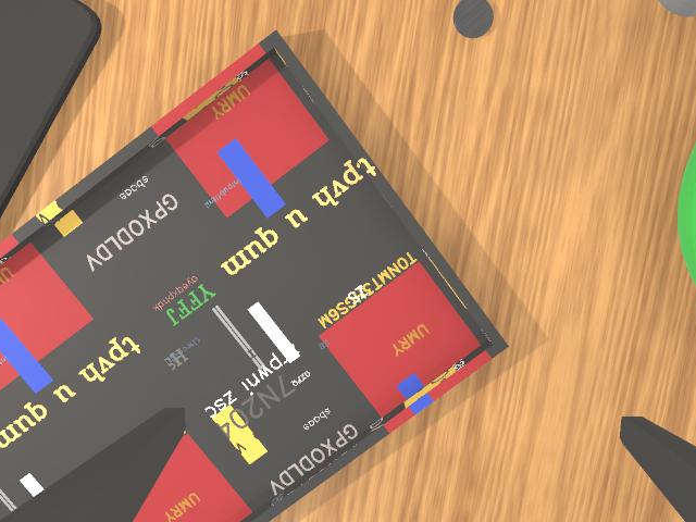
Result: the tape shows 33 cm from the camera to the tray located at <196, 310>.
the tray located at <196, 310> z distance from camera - 33 cm
